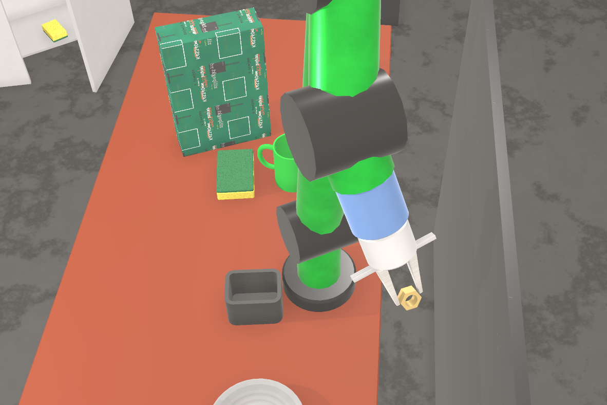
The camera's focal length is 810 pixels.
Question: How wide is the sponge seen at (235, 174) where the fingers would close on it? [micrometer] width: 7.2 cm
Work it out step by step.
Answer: Physical size ≈ 7.2 cm (from the question)
Answer: 7.2 cm
